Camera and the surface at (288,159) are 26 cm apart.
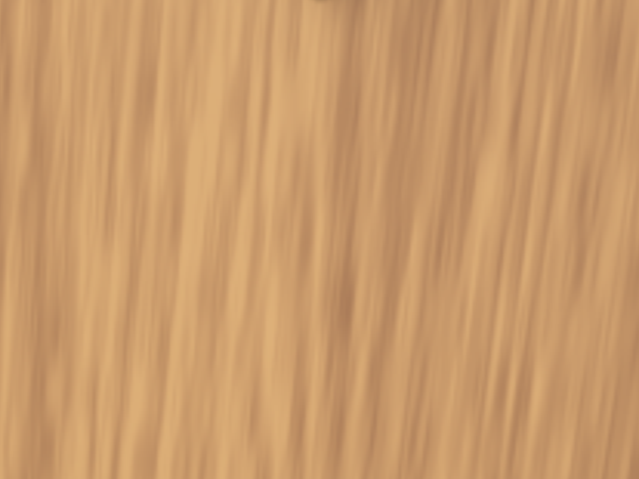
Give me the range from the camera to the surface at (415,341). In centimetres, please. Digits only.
25.7
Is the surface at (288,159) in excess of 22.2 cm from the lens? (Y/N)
Y.
